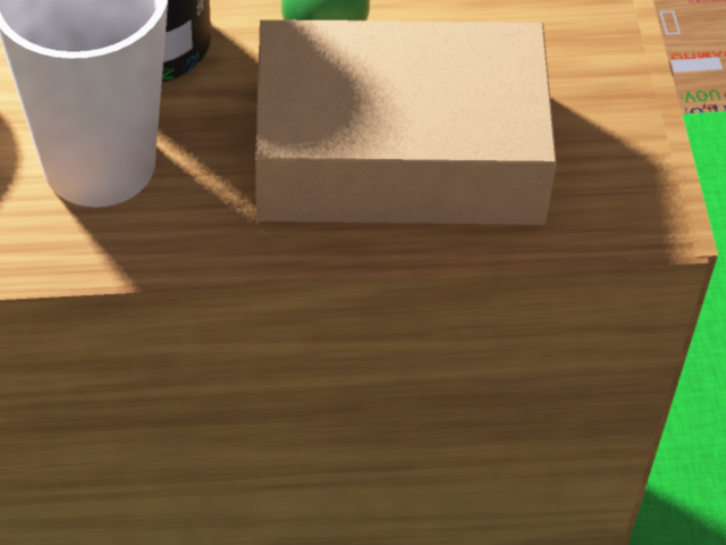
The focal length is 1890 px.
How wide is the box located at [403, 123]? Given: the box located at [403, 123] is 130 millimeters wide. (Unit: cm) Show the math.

Actual size = 13.0 cm (given)
No estimate is needed, so the answer is 13.0 cm.
